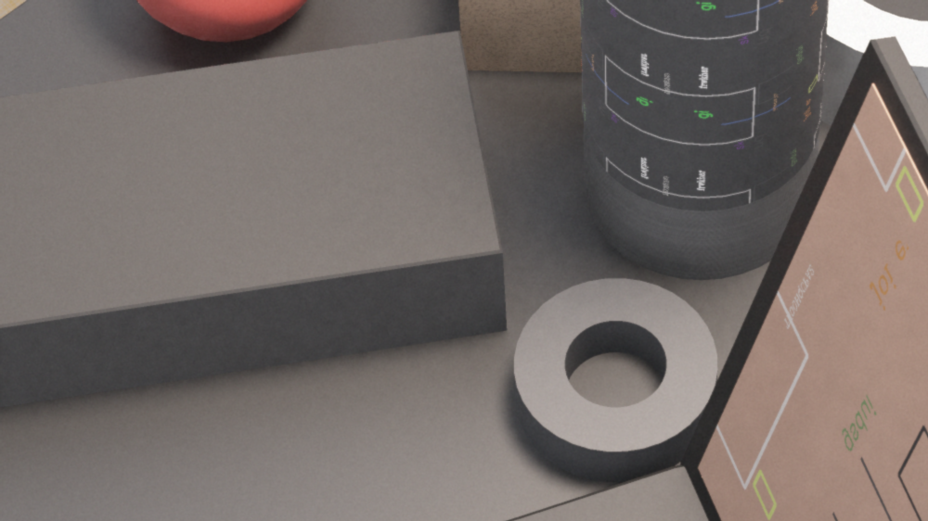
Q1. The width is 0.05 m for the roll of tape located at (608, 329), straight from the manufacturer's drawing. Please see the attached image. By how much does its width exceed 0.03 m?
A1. 0.02 m

